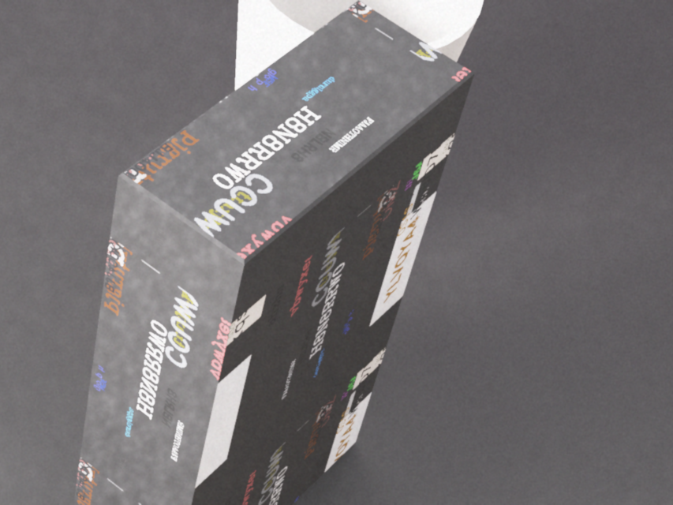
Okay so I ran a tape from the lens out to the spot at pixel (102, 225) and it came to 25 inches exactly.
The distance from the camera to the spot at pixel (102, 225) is 25 inches.
